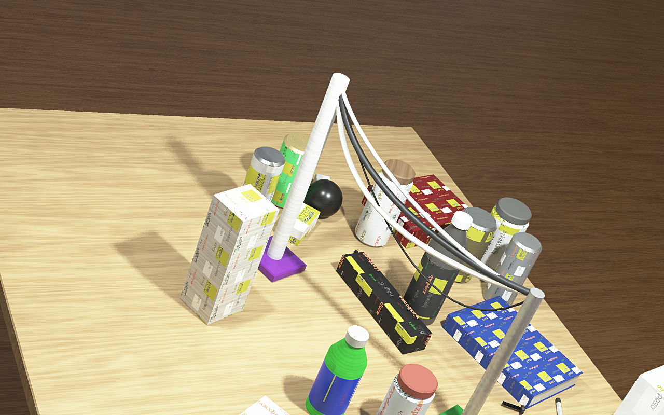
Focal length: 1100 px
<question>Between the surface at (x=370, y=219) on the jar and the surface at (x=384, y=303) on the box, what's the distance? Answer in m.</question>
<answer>About 0.2 metres.</answer>
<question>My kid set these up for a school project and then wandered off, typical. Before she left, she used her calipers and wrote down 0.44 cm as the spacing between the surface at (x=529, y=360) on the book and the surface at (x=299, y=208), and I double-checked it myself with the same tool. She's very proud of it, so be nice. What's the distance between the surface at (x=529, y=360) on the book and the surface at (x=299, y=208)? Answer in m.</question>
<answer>About 0.44 metres, going by the photo. Is 0.44 cm a typo?</answer>
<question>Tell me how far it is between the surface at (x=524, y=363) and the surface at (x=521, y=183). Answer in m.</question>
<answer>About 2.12 metres.</answer>
